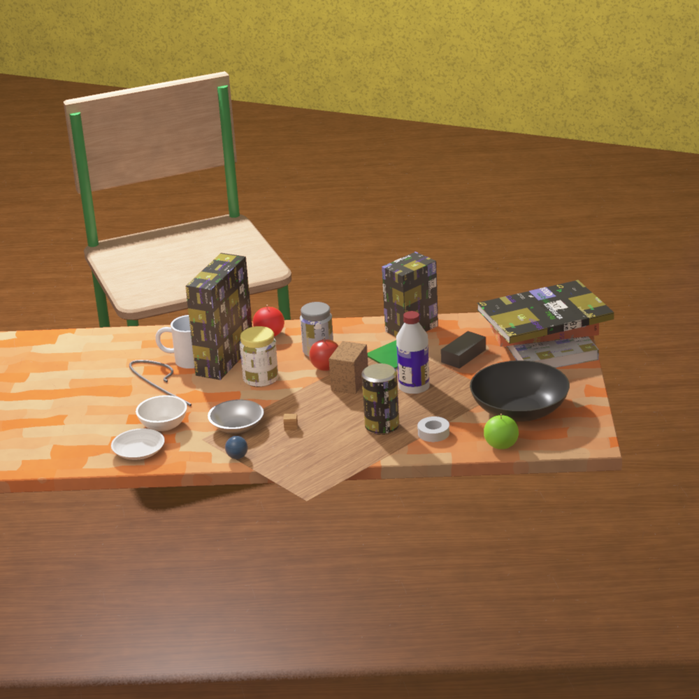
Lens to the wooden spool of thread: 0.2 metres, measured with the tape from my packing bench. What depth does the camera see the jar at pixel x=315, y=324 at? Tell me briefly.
Its depth is about 3.4 metres.
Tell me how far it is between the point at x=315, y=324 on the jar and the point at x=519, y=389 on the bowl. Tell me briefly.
It comes to 0.4 metres.
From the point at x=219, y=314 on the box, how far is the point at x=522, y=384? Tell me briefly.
Straight line: 0.6 metres.
